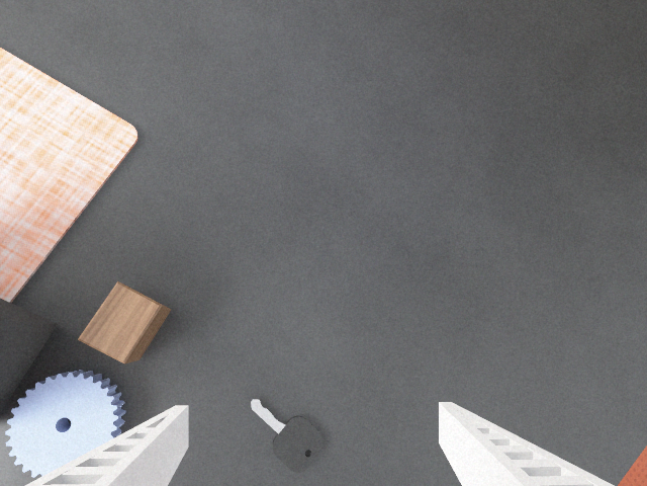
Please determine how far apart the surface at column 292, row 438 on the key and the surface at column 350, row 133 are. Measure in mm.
207 millimetres

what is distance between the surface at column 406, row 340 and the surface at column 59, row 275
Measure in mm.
217 millimetres

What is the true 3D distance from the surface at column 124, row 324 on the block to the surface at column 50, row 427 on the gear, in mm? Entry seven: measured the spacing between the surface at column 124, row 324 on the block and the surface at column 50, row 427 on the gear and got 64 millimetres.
64 millimetres

